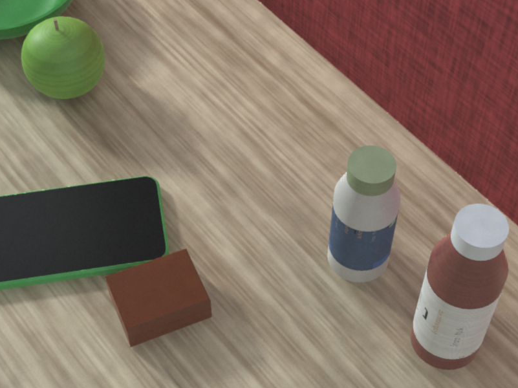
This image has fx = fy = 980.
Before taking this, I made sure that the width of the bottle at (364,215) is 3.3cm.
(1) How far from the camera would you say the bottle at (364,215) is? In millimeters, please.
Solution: 495 millimetres.
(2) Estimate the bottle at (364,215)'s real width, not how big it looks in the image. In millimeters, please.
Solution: 33 millimetres.
